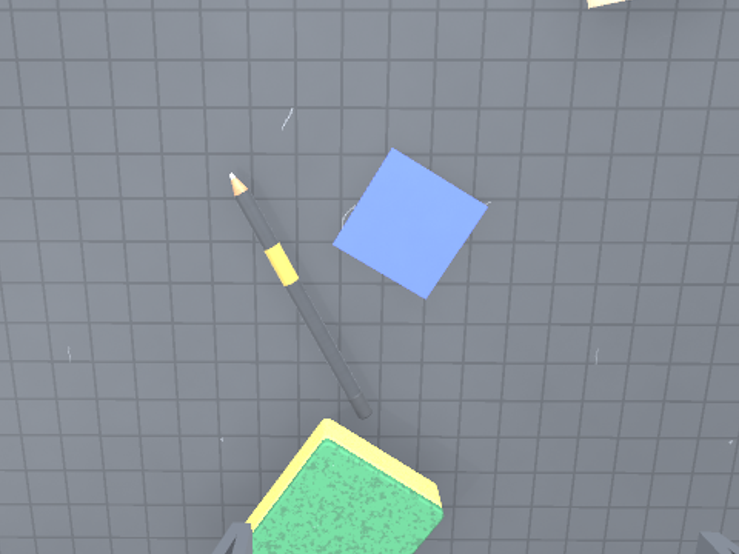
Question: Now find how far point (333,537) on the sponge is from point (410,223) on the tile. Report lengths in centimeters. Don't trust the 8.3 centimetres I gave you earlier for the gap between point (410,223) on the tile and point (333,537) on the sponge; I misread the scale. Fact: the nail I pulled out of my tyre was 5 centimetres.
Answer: 16.5 cm.

